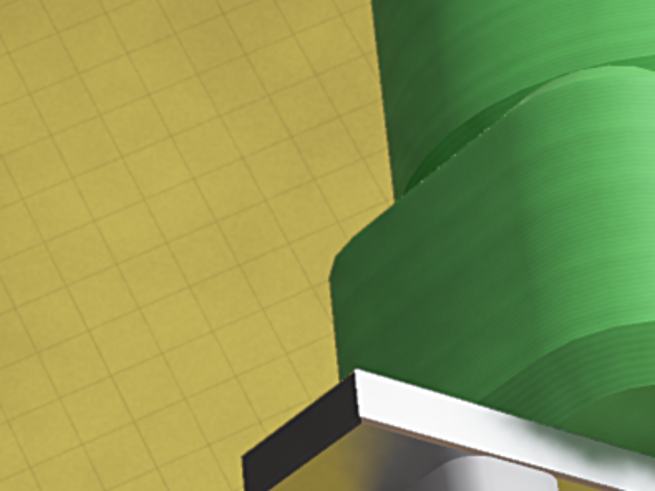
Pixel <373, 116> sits 49.4 centimeters from the camera.
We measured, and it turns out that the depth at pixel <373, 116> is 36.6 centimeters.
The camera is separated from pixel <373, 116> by 36.6 centimeters.
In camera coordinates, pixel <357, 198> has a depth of 36.1 centimeters.
